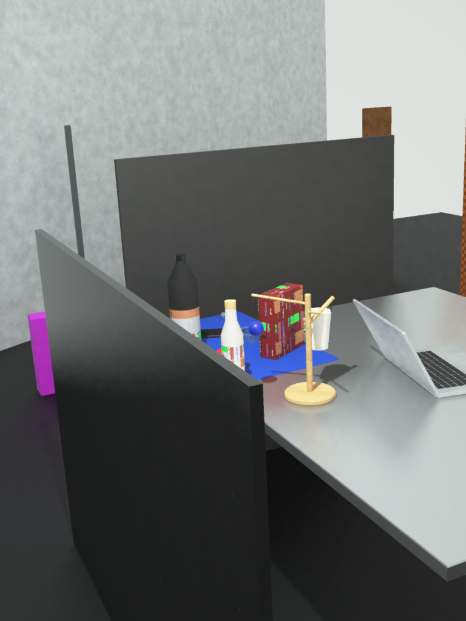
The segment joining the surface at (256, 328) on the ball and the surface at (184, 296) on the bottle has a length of 1.1 ft.
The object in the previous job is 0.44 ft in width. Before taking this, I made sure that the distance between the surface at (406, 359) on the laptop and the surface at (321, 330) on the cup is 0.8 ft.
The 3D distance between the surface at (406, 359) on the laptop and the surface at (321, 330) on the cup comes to 0.8 ft.
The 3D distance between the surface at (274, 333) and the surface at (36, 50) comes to 10.2 ft.
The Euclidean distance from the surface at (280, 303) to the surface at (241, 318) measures 1.5 ft.
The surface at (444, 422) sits 6.1 ft from the camera.
